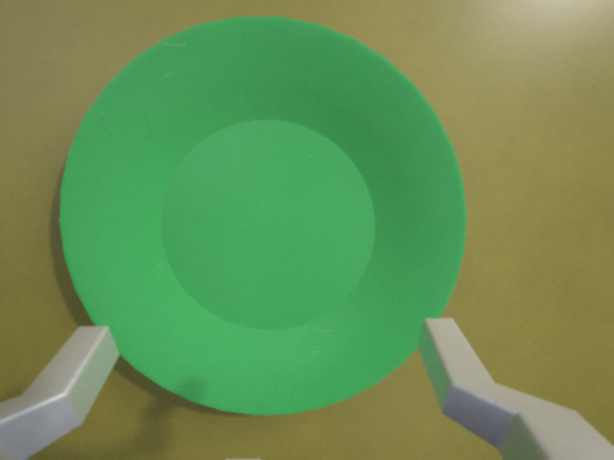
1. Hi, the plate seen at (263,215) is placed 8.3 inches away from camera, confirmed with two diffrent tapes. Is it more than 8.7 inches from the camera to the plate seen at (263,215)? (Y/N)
N
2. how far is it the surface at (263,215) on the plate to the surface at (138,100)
roughly 3.5 inches
